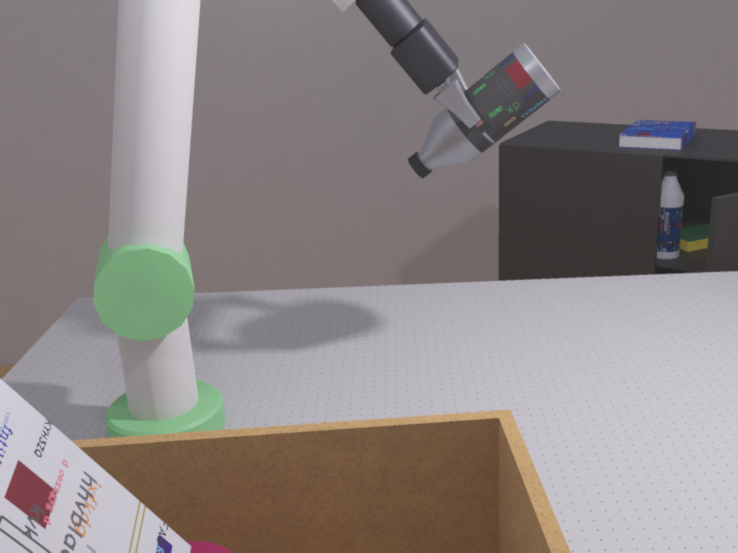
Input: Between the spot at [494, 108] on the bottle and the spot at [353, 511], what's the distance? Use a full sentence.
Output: Going straight from the spot at [494, 108] on the bottle to the spot at [353, 511] covers 474 millimetres.
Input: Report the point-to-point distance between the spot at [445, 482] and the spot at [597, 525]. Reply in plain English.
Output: Straight-line distance, the spot at [445, 482] to the spot at [597, 525]: 207 millimetres.
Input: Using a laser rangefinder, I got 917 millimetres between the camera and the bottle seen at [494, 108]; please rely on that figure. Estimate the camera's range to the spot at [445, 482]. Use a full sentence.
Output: Relative to the camera, the spot at [445, 482] sits at a depth of 663 millimetres.
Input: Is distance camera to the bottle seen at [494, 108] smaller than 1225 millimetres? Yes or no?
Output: Yes
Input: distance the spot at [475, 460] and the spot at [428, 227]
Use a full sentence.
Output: A string stretched from the spot at [475, 460] to the spot at [428, 227] would measure 2722 millimetres.
